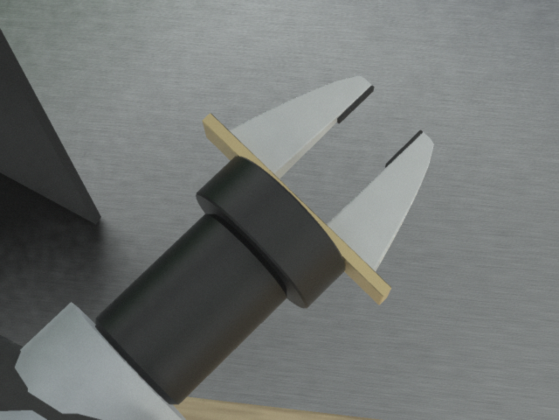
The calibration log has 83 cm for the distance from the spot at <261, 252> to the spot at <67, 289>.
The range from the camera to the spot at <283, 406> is 107 cm.
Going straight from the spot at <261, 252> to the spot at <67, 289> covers 83 cm.
